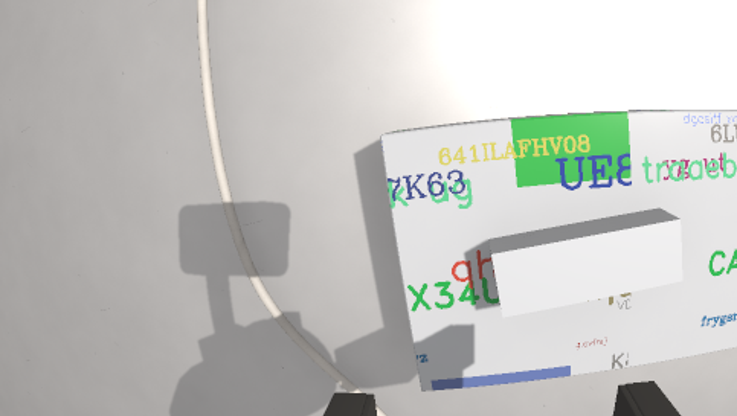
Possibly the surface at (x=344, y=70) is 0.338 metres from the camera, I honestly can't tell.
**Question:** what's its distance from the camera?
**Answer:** The camera is 0.25 metres from the surface at (x=344, y=70).

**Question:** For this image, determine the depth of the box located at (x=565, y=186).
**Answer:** It's roughly 0.193 metres from the lens.

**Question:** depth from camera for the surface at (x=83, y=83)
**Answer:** 0.286 metres, roughly.

